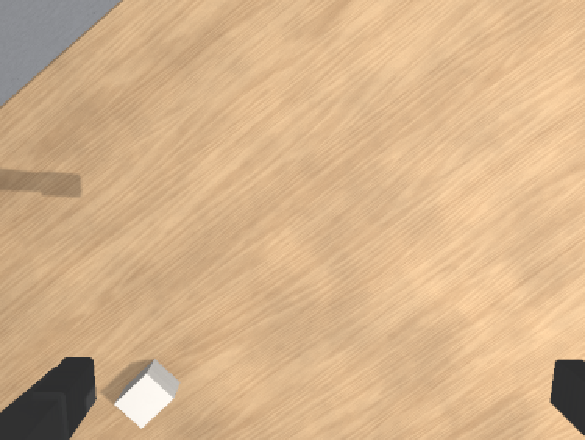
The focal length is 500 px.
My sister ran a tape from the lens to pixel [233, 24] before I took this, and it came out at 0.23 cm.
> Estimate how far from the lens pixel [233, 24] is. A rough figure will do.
0.23 cm can't be right. It looks like about 32 cm.
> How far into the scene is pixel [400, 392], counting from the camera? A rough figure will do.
About 37 cm
